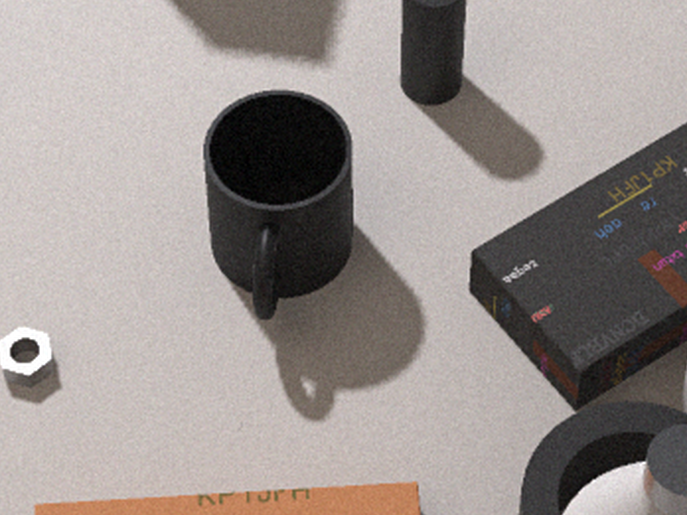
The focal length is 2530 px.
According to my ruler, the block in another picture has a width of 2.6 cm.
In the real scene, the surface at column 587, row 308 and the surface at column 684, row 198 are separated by 9 cm, point to point.
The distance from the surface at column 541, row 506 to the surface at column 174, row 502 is 18 cm.
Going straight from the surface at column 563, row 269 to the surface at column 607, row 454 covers 10 cm.
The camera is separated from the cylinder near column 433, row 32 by 135 cm.
